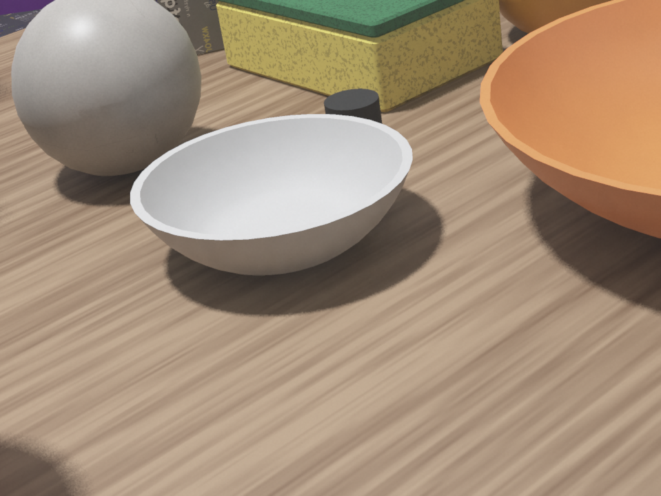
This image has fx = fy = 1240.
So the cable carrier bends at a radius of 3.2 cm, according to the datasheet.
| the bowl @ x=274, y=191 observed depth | 40.7 cm. |
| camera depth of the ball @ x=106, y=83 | 41 cm. |
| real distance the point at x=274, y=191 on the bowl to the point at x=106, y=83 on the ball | 6.6 cm. |
